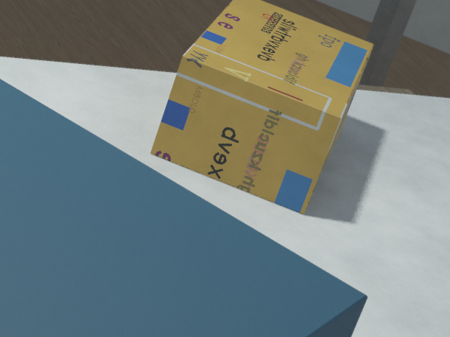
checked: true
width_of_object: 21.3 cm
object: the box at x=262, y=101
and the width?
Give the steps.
Physical size ≈ 21.3 cm, as given
There's nothing to calculate: the width is 21.3 cm.
